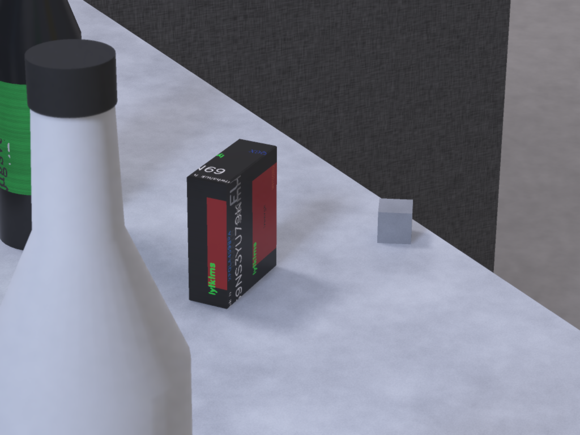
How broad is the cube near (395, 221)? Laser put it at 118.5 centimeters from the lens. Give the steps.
Depth ≈ 118.5 cm (given)
Edges: (378, 220), (412, 222)
Size in pixels = √((412 - 378)² + (222 - 220)²) = 34 px
Focal length ≈ 1740 px
Actual size = depth · size in pixels / focal length = 118.5 · 34 / 1740 = 2.3 cm
